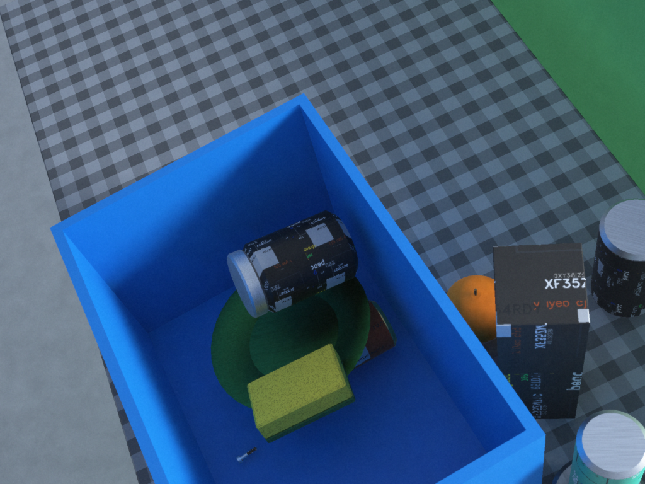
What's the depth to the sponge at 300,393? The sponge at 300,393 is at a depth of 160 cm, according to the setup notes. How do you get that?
Distance from the camera = 160.0 cm (from the question)
No estimate is needed, so the answer is 160.0 cm.
